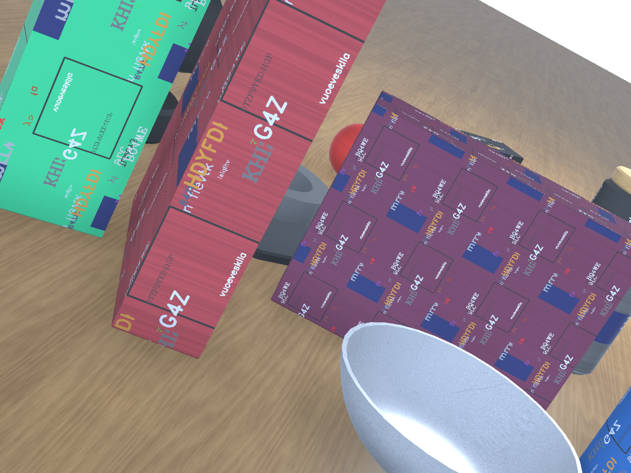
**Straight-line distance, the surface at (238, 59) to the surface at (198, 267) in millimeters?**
123

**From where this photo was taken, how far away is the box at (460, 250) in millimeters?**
689

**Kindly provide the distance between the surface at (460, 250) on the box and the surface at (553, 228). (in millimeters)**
64

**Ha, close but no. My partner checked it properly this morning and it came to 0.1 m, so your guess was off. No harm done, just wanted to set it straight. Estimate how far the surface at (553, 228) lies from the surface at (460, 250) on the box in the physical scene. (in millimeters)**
100

